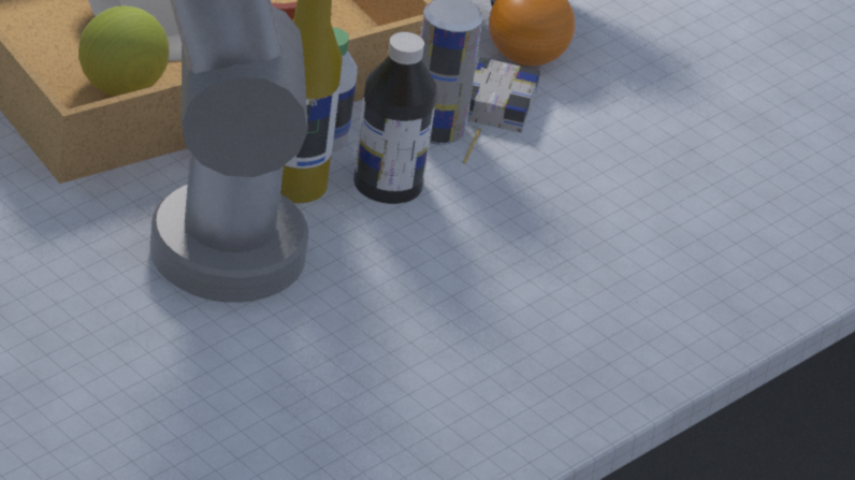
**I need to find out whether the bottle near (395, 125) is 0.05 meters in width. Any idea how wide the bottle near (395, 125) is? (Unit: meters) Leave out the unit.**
0.06

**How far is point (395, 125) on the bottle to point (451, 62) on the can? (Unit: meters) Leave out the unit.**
0.1

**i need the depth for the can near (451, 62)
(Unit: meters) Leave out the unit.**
2.81

